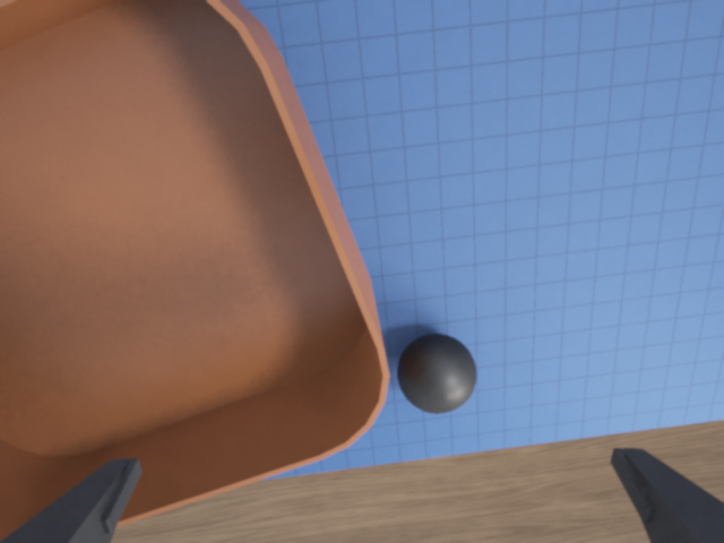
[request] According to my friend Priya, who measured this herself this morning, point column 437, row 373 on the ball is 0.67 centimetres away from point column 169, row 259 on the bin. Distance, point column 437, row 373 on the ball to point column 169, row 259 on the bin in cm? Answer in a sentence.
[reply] Roughly 13.8 centimetres. The 0.67 centimetres figure must have the wrong number or unit.
